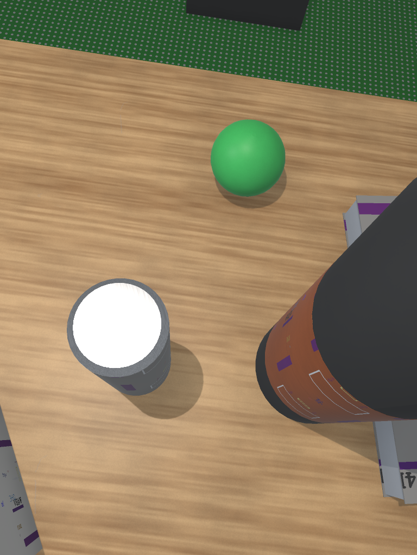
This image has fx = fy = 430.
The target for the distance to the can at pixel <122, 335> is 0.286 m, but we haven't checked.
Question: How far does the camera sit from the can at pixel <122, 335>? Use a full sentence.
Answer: Relative to the camera, the can at pixel <122, 335> sits at a depth of 0.22 m.

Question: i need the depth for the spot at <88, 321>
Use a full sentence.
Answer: Measured from the camera, the spot at <88, 321> is 0.221 m away.

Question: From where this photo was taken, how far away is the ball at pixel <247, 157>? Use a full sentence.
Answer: Relative to the camera, the ball at pixel <247, 157> sits at a depth of 0.35 m.

